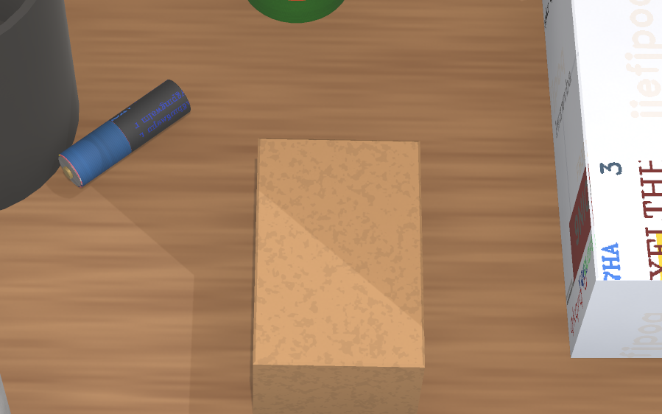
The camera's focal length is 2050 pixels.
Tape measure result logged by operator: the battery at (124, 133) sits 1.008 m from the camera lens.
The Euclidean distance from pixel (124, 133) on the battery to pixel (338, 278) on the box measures 0.15 m.
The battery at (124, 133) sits 1.008 m from the camera.
